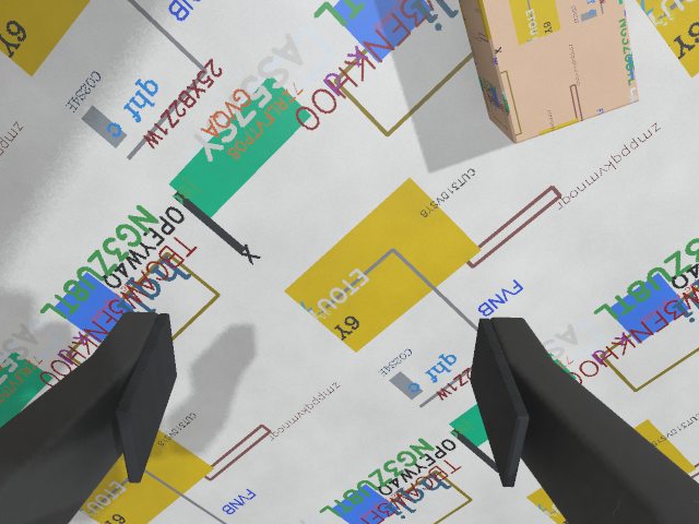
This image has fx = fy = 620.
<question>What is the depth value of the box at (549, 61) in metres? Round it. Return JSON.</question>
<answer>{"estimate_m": 0.2}</answer>
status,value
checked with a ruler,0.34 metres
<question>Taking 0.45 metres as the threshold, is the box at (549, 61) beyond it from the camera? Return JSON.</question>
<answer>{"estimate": false}</answer>
